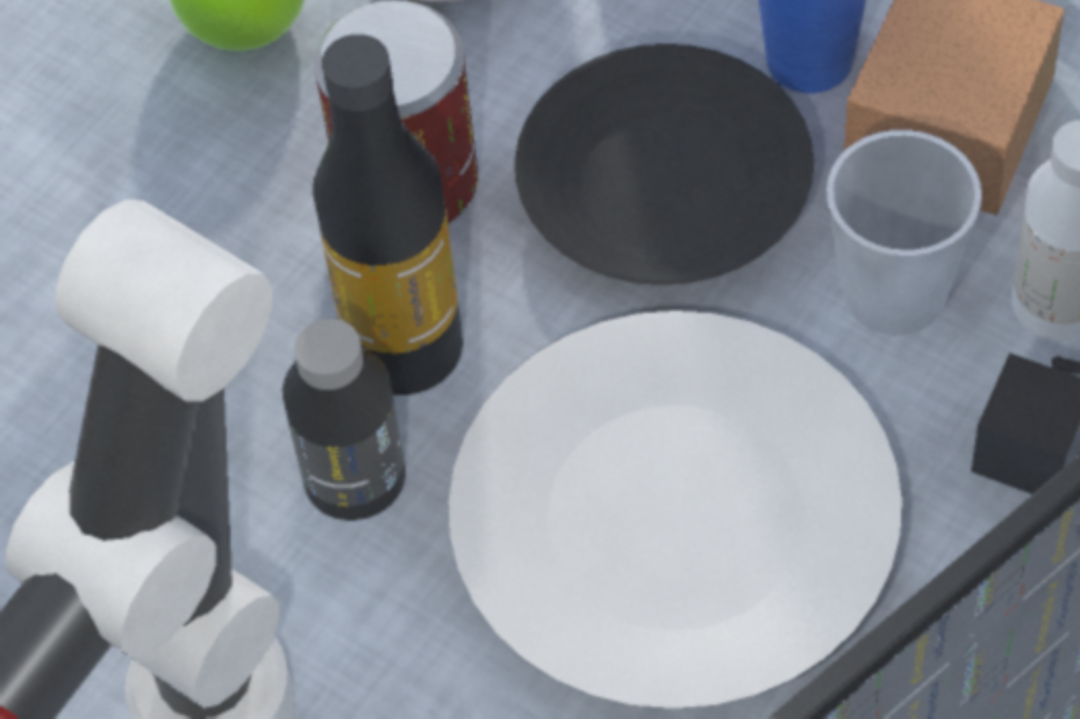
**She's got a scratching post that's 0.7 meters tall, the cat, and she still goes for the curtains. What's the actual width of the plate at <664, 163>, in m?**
0.15

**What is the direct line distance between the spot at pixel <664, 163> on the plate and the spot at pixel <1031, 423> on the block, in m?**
0.26

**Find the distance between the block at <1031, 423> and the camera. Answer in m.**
1.35

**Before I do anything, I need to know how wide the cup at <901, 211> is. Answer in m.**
0.07

